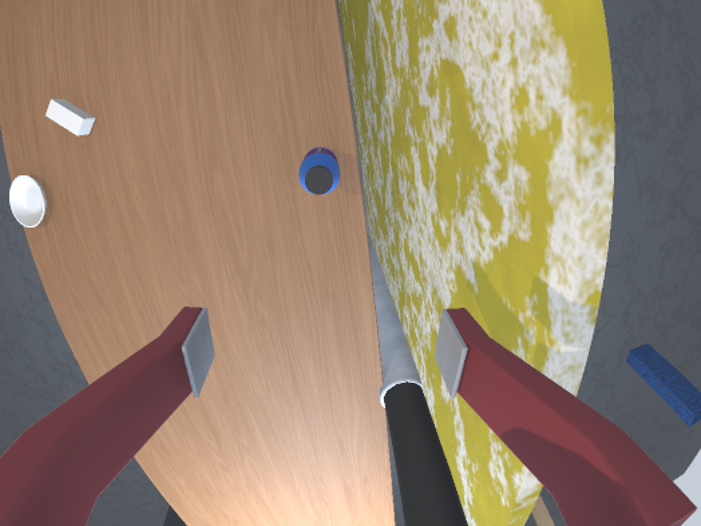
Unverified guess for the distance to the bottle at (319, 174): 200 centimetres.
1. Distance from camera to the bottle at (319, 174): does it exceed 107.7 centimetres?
nope
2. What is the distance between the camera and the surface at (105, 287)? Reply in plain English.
Measured from the camera, the surface at (105, 287) is 57.1 centimetres away.
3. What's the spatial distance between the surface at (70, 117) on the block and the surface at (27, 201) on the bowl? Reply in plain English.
Measured point to point, the surface at (70, 117) on the block and the surface at (27, 201) on the bowl are 20.9 centimetres apart.
